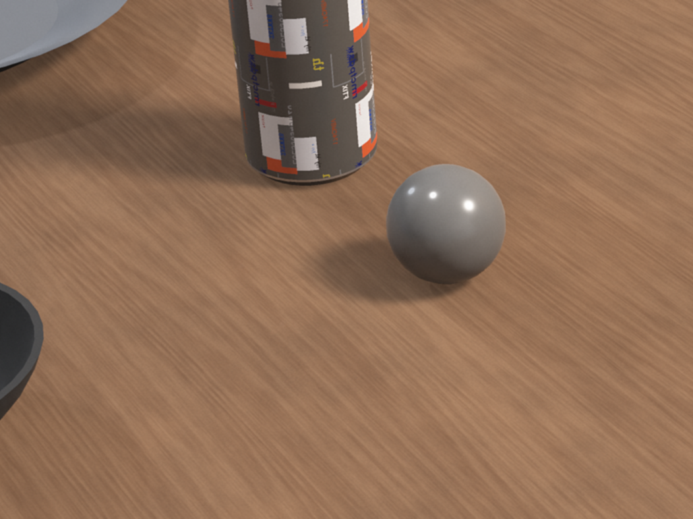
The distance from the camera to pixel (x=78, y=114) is 0.846 m.
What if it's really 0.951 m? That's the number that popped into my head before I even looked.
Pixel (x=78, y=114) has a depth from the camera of 0.846 m.
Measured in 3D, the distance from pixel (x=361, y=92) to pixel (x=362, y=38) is 0.022 m.
